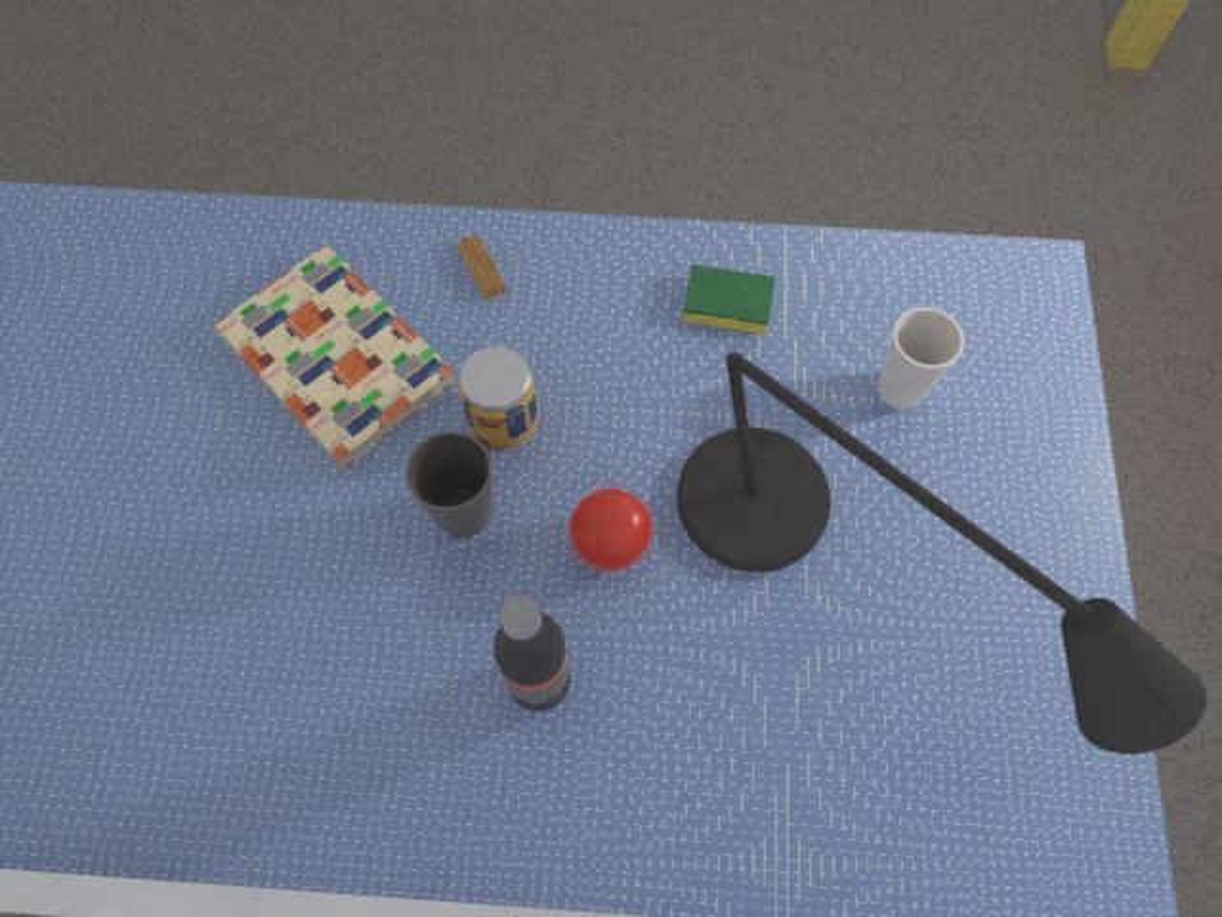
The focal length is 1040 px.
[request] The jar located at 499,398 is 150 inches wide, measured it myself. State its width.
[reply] 150 inches can't be right. It looks like about 2.8 inches.
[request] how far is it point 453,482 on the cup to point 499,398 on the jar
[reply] I get 4.3 inches.
